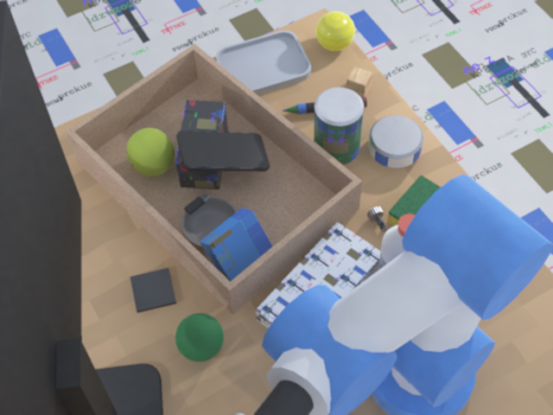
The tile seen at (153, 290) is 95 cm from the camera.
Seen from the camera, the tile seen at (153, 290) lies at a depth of 95 cm.
